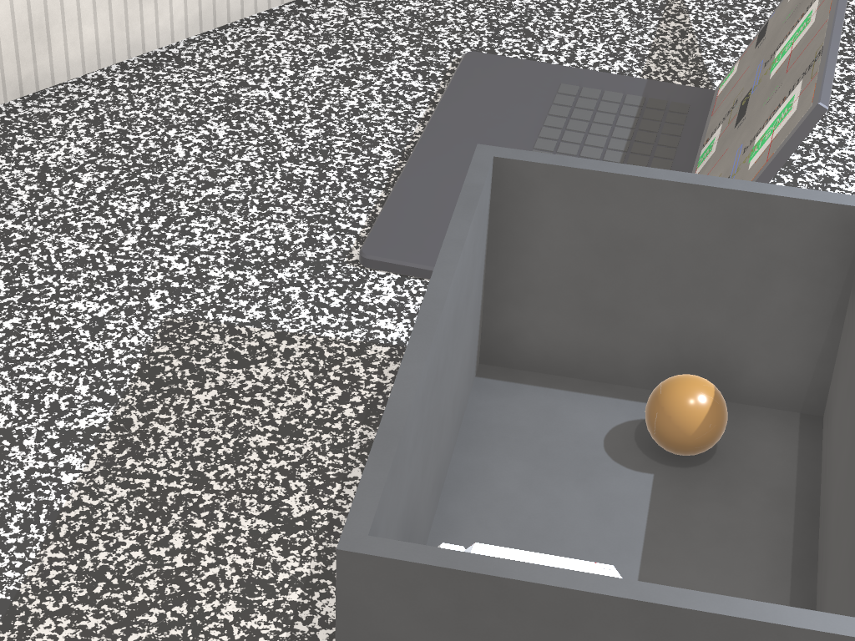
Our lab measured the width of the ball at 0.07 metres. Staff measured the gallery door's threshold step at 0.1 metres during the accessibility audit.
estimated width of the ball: 0.07 metres
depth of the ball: 1.55 metres
